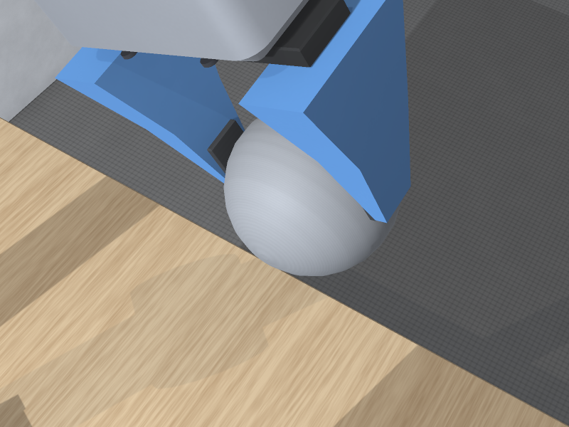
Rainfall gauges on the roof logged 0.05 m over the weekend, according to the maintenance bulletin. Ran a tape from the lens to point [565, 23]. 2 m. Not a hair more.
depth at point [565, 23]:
2 m.
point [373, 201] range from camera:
0.24 m.
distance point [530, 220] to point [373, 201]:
1.48 m.
